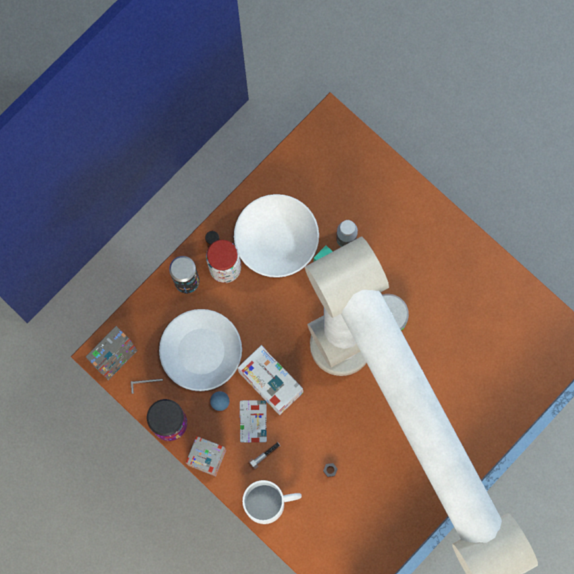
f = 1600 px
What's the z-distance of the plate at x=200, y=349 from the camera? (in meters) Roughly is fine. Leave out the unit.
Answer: 3.3
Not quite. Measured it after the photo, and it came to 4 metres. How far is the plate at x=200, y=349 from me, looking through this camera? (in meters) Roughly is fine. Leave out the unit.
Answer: 4
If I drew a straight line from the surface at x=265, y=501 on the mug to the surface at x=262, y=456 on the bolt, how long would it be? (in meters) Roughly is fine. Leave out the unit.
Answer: 0.1
